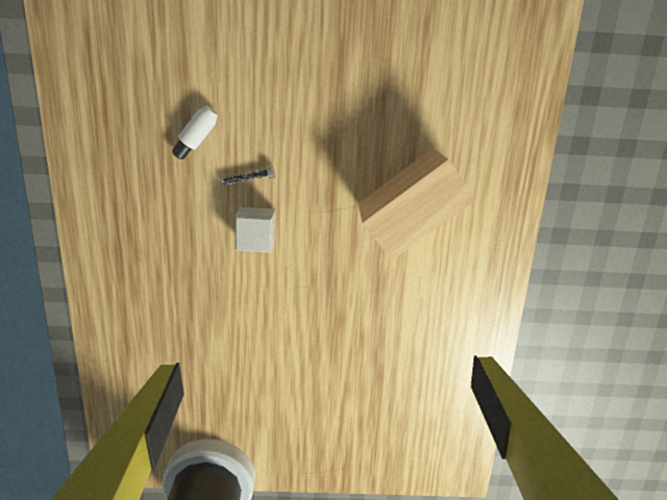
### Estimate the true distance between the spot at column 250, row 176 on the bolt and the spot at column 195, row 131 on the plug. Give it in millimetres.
Around 54 mm.

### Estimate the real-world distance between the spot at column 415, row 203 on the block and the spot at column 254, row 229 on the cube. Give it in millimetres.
I get 127 mm.

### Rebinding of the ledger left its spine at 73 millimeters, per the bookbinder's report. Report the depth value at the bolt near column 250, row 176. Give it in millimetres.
The depth is 402 mm.

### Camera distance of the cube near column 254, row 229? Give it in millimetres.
Somewhere near 395 mm.

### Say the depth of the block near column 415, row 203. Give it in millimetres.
361 mm, roughly.

